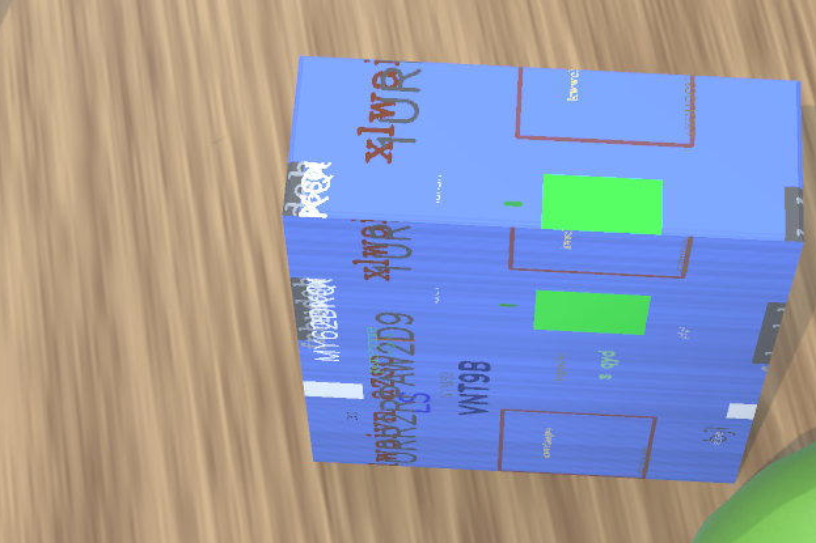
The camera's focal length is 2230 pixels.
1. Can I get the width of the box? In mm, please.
76
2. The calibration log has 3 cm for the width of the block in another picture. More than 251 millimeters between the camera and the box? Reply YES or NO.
YES
